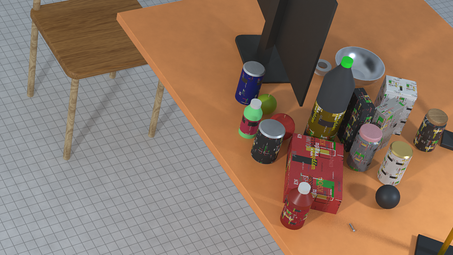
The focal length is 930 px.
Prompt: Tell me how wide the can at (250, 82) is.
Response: Roughly 0.06 m.

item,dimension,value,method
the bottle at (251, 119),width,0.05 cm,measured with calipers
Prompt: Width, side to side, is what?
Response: Roughly 0.05 m. The 0.05 cm figure must have the wrong number or unit.

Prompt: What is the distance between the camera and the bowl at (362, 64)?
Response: The bowl at (362, 64) sits about 2.94 m away.

